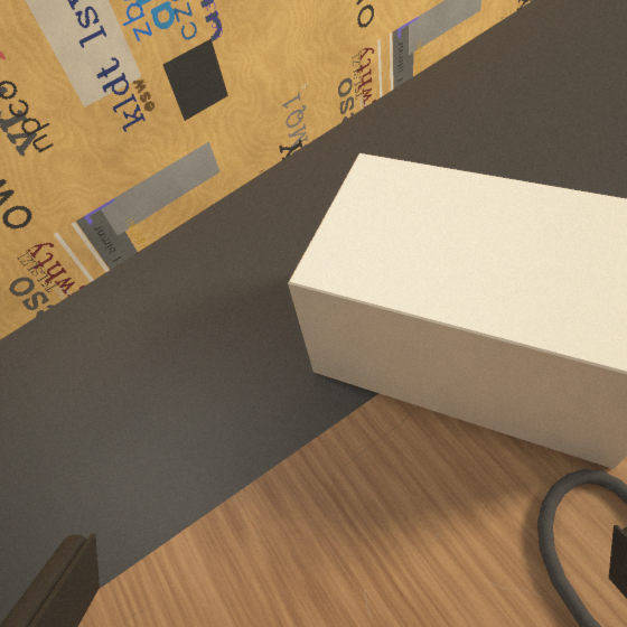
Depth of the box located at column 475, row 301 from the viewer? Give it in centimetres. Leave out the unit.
21.9
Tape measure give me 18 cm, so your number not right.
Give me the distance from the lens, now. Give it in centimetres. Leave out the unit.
18
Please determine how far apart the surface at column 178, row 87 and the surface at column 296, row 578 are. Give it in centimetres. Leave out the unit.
34
